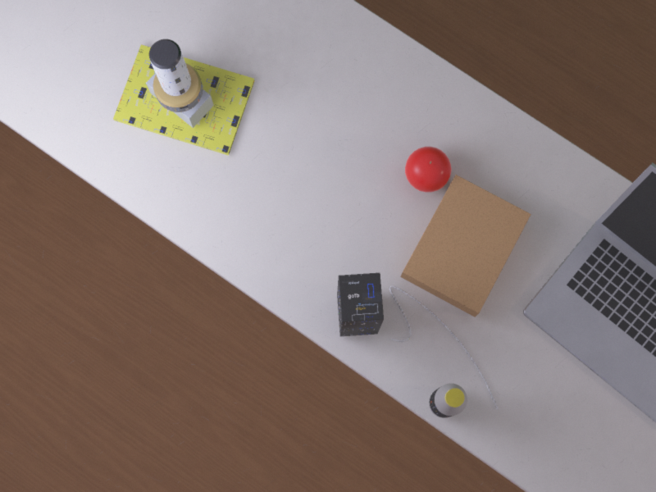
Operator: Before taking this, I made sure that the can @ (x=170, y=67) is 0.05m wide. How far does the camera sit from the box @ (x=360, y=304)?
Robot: 1.59m
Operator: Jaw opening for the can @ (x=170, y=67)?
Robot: 0.05m
